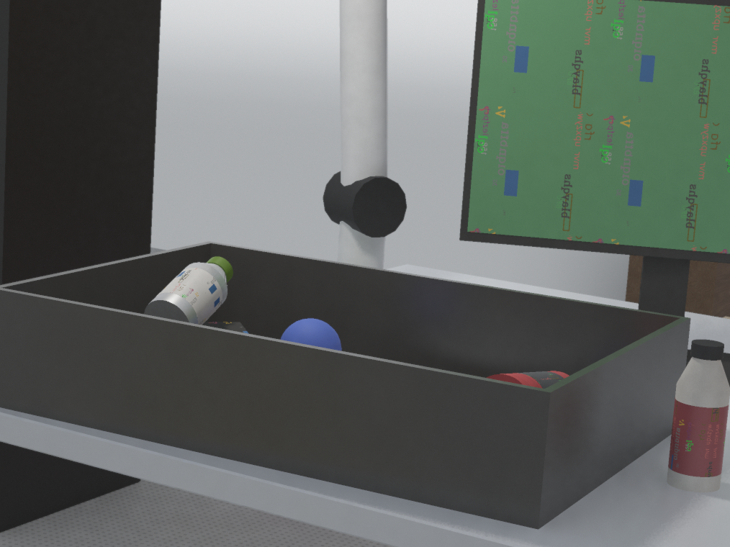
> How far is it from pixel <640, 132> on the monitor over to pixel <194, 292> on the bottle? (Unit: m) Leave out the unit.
0.62
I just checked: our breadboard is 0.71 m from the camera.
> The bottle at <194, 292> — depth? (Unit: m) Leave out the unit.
1.66
